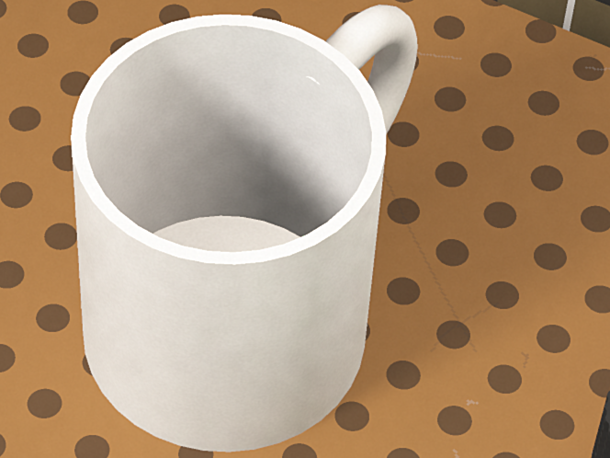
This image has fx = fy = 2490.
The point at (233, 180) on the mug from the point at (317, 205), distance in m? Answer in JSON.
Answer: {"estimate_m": 0.022}
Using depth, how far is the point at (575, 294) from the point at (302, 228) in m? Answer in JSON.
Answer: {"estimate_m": 0.069}
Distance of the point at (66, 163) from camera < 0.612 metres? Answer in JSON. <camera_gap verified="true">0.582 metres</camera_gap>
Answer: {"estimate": true}
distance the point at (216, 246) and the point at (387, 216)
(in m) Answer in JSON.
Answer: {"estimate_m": 0.041}
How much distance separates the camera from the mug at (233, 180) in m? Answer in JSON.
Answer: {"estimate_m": 0.559}
